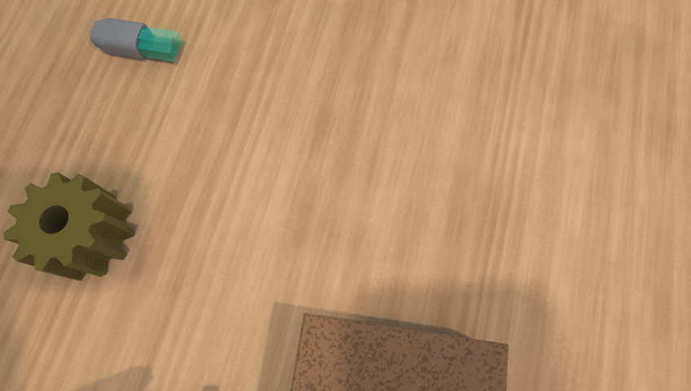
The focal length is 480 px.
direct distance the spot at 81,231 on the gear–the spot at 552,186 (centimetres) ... 17.8
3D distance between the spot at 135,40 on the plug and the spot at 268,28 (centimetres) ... 5.8
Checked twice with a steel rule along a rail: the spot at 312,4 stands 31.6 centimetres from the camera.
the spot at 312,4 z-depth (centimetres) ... 31.6
